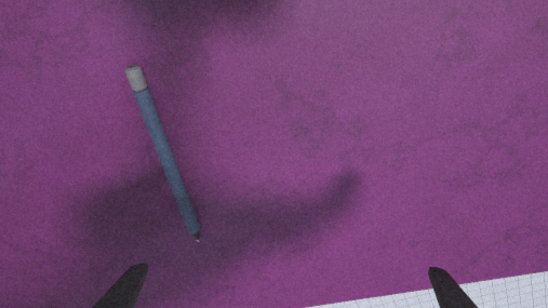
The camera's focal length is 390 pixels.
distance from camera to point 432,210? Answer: 0.227 m
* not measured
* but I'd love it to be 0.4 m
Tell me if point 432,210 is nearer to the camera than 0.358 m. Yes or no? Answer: yes
